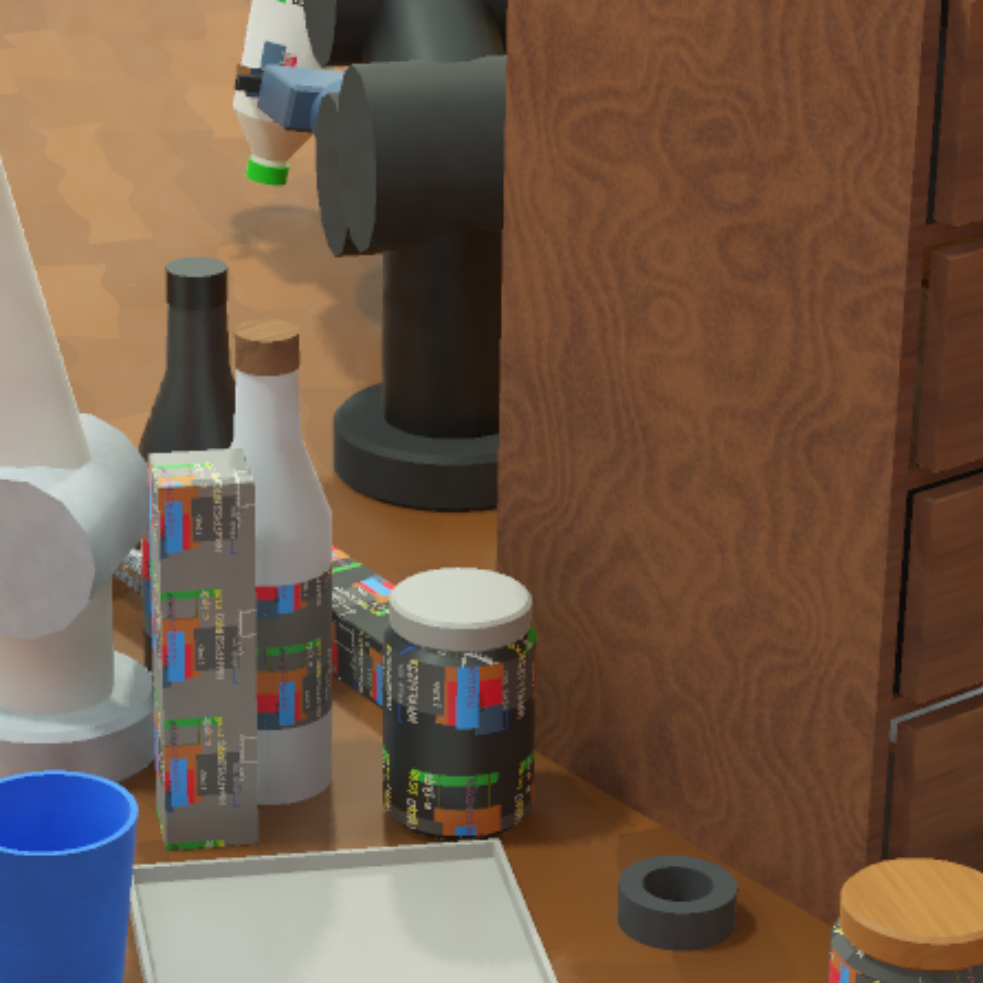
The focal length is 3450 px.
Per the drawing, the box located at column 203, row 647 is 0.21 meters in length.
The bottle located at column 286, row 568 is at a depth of 1.78 meters.
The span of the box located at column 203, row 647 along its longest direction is 0.21 meters.
